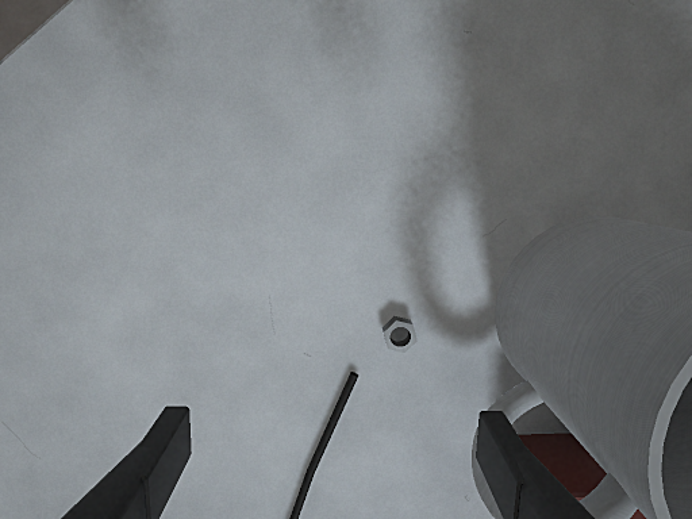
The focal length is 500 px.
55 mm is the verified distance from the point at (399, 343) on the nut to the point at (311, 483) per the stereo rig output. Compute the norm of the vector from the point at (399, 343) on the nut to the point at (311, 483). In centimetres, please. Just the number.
5.5

